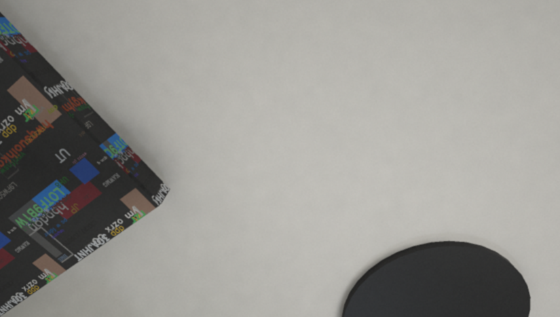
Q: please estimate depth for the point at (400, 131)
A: about 5.7in
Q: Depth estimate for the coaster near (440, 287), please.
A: about 6.7in
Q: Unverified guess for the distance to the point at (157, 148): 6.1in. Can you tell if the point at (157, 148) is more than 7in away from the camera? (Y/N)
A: N
